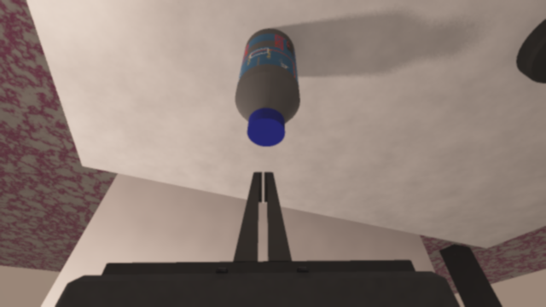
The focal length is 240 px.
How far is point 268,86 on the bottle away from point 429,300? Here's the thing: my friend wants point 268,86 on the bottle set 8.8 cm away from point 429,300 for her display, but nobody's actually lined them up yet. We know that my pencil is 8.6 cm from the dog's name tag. 16.3 cm.
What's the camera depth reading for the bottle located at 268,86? 19.3 cm.
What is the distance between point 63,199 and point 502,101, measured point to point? 278.7 cm.
